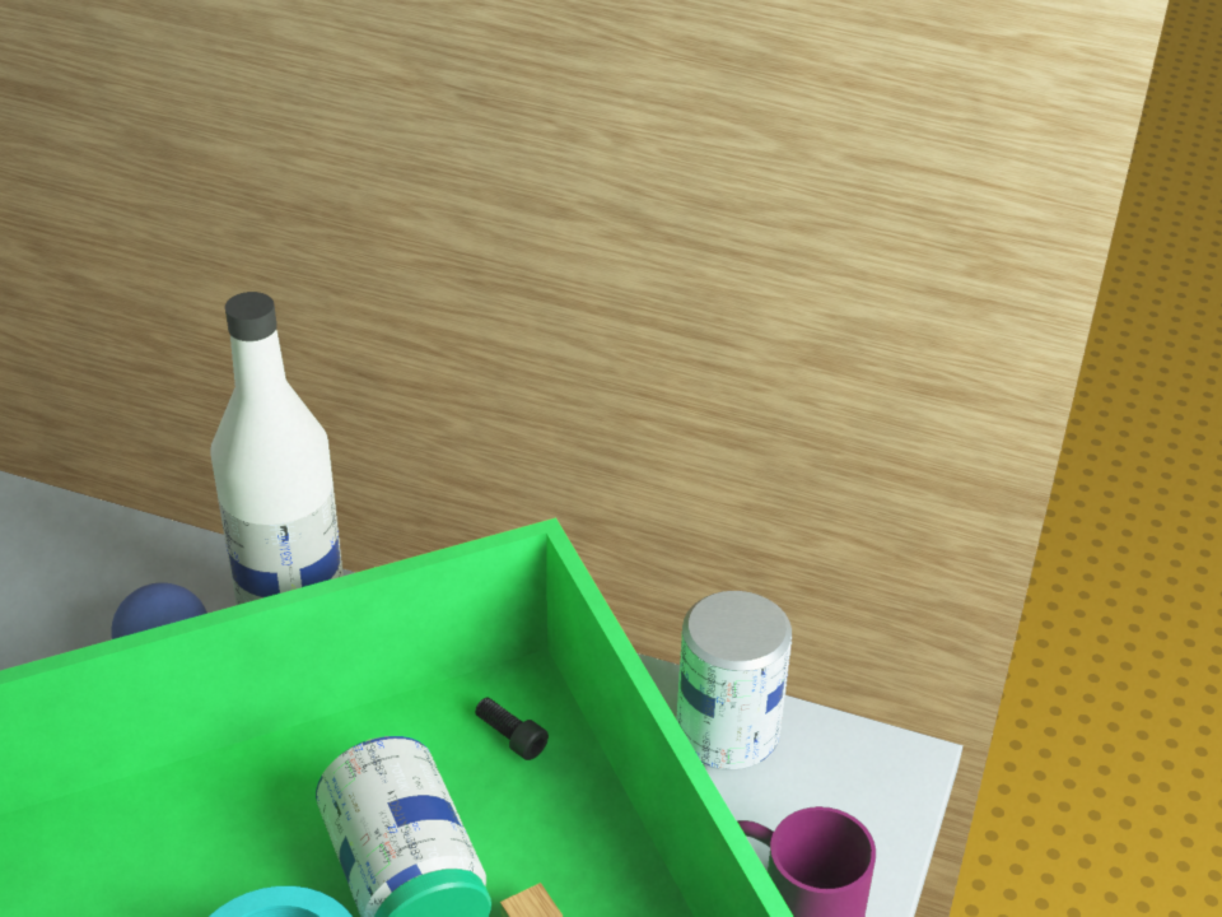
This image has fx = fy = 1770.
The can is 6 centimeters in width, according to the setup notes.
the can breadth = 6 centimeters
